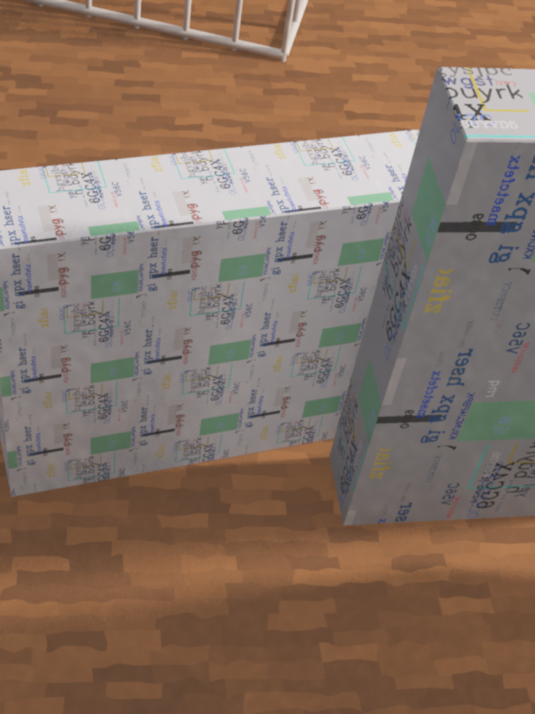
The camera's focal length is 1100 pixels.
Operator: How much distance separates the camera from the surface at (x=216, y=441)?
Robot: Maybe 67.5 cm.
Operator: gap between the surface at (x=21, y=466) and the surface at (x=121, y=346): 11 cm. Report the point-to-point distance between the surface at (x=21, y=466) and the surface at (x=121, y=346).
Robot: Based on your figure, 11 cm.
